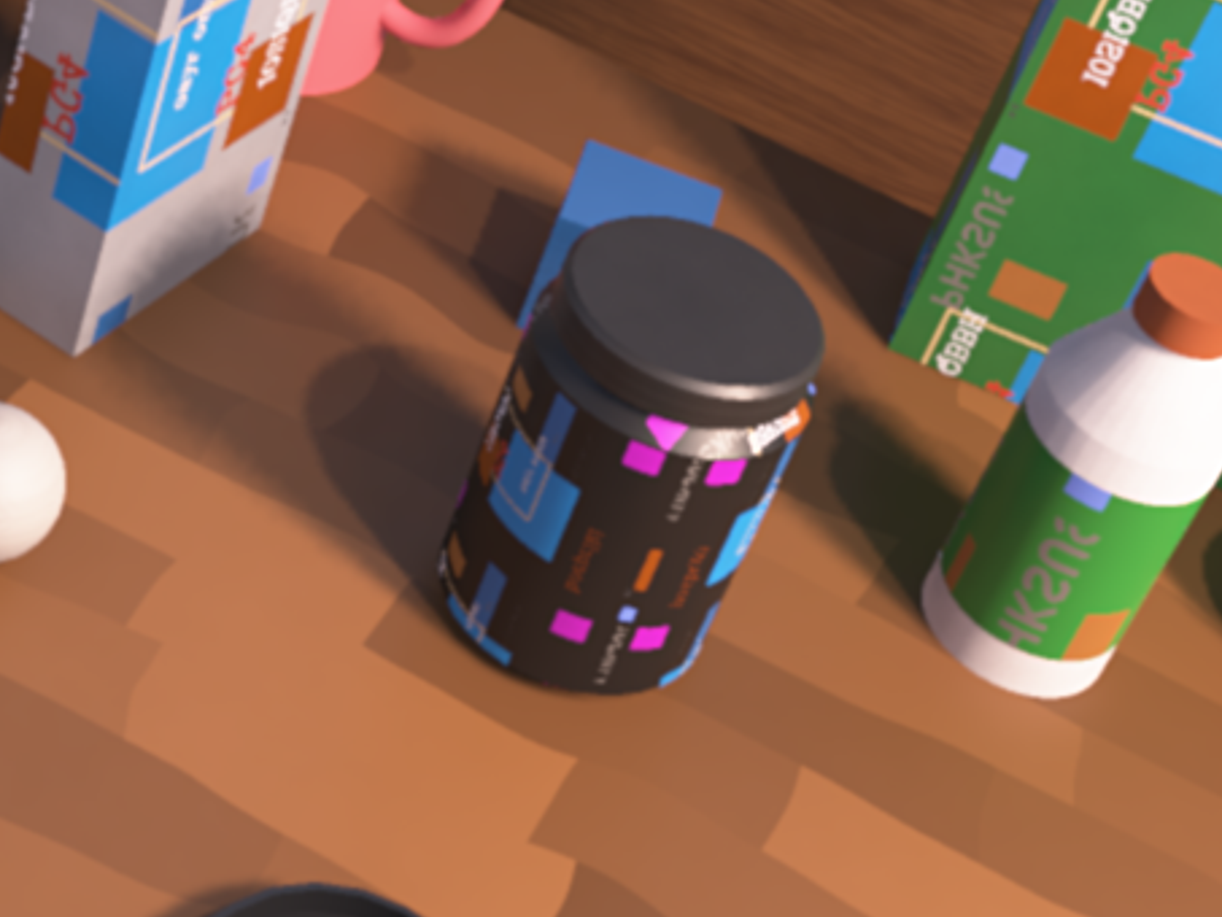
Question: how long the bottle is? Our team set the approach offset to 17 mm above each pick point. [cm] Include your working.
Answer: Distance ≈ 84.3 cm
Edge pixels: (985, 678), (1215, 265)
Size in the image = sqrt((1215 - 985)^2 + (678 - 265)^2) = 473 px
Focal length ≈ 2970 px
Actual size = distance * size in the image / focal length = 84.3 * 473 / 2970 = 13.4 cm
